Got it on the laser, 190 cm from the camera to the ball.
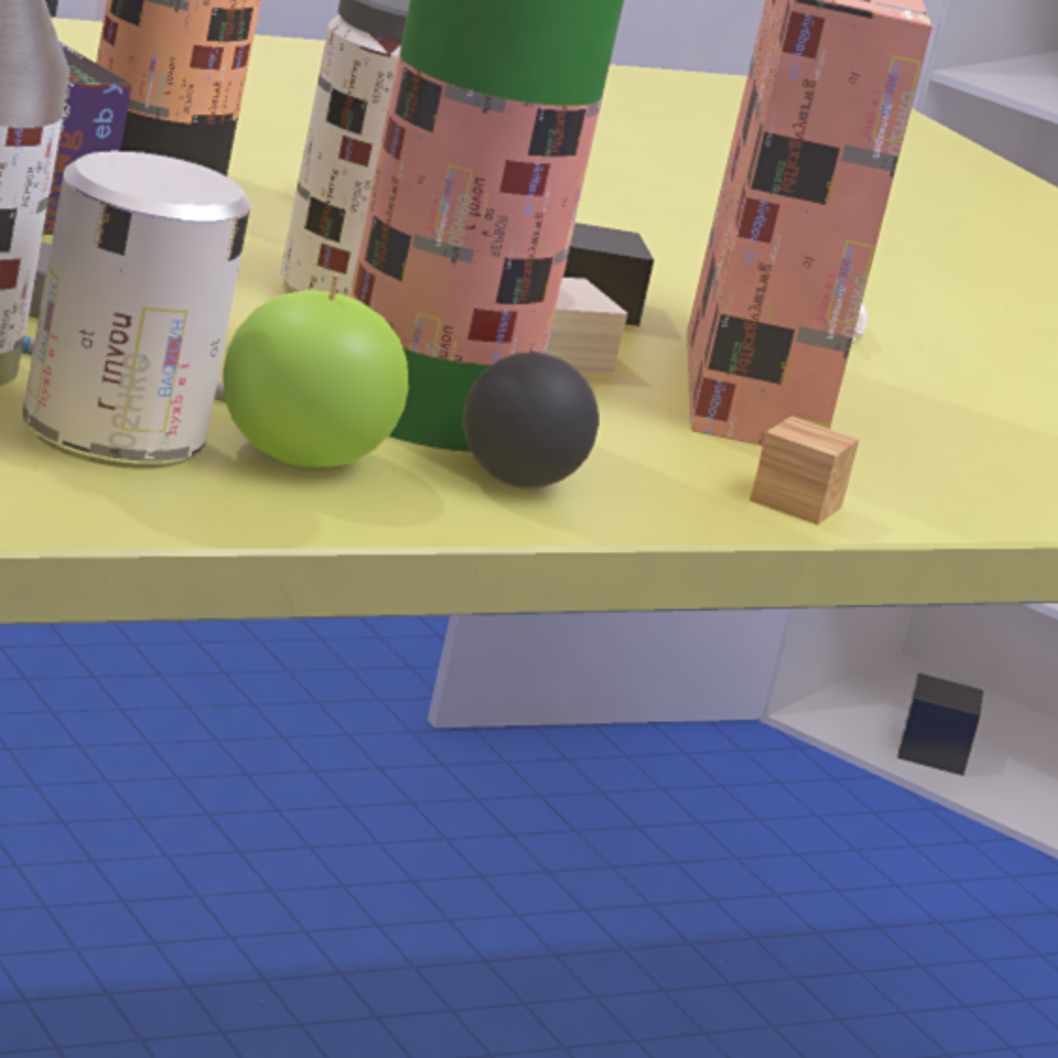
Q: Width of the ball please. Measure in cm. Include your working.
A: Depth = 190.0 cm (your figure)
Opposite edges: (463, 420), (598, 420)
Size in pixels = 598 - 463 = 135 px
Focal length: about 3300 px
Real size = depth * size in pixels / focal length = 190.0 * 135 / 3300 = 7.8 cm
